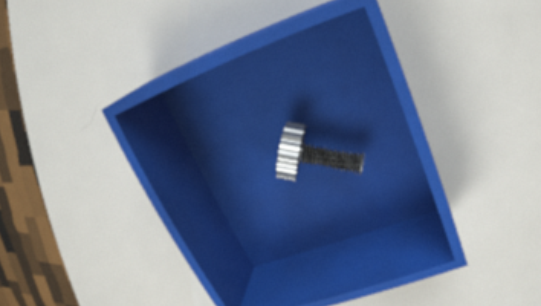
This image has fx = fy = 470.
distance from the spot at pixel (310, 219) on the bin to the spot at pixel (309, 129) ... 54 mm.
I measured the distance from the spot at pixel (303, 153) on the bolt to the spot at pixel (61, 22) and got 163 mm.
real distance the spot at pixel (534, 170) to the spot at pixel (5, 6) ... 1478 mm.
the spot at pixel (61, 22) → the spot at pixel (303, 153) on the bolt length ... 163 mm.
